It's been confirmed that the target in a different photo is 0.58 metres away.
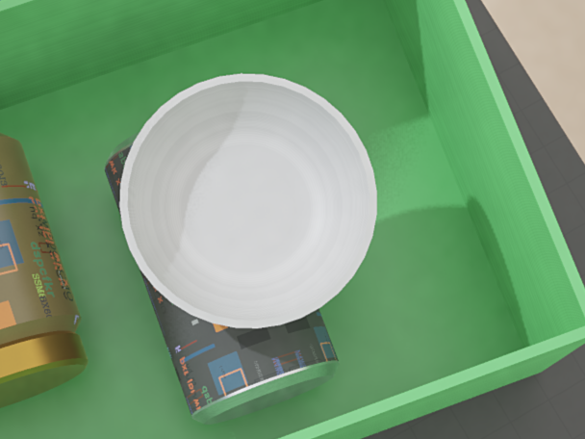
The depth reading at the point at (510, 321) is 0.728 metres.
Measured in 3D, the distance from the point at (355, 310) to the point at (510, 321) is 0.069 metres.
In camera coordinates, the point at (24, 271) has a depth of 0.656 metres.
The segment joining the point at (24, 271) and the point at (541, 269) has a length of 0.208 metres.
